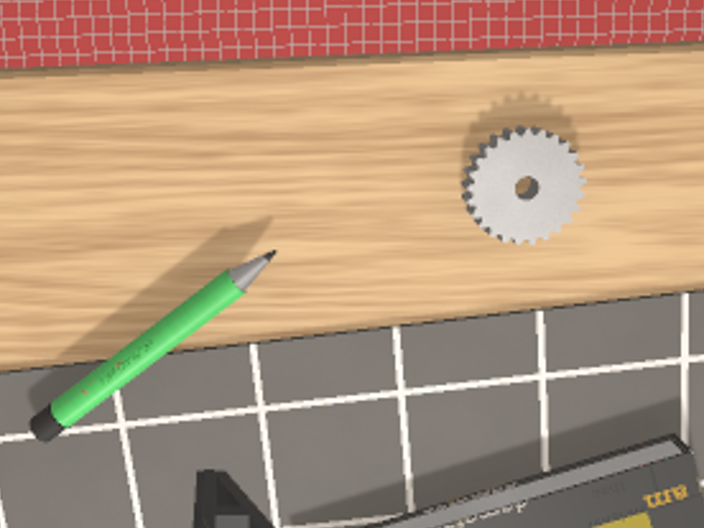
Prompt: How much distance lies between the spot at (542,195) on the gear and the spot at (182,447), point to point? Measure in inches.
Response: Roughly 6 in in a straight line.

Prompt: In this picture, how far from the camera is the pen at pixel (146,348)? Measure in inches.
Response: Roughly 11 in from the viewpoint.

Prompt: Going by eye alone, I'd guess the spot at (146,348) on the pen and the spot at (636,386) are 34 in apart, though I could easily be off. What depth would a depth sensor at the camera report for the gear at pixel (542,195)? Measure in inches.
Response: Estimated at 11 in.

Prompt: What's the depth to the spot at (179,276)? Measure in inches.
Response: About 11 in.

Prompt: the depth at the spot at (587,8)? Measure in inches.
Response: It's about 39 in away.

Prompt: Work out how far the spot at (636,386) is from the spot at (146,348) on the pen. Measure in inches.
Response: Straight line: 7 in.

